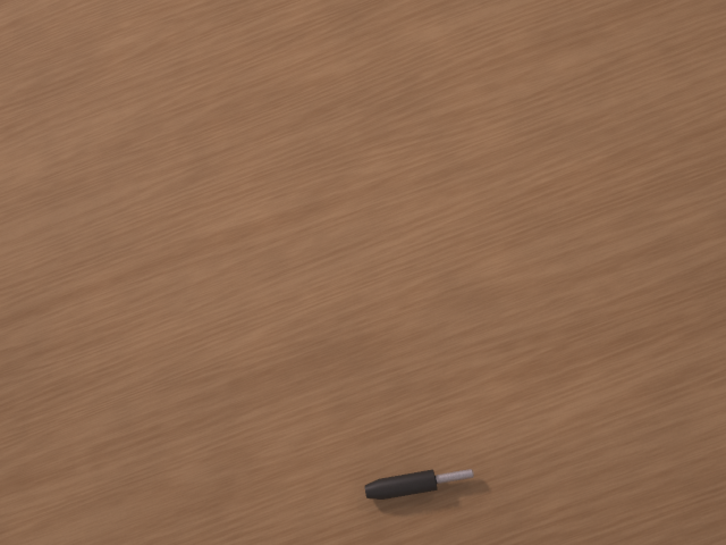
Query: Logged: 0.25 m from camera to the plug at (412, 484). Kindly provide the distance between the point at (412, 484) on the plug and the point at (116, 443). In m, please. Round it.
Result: 0.15 m
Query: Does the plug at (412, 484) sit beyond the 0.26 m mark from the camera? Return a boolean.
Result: false
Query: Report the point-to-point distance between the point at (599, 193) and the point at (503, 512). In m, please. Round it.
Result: 0.16 m
